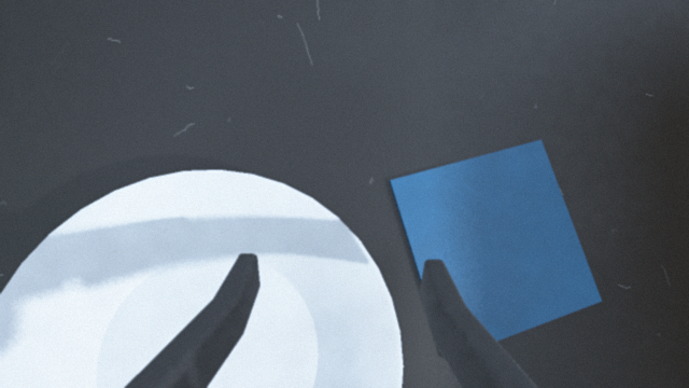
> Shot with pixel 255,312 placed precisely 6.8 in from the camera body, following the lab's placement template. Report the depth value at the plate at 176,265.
6.7 in
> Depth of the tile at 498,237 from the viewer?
7.8 in
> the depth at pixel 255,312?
6.8 in
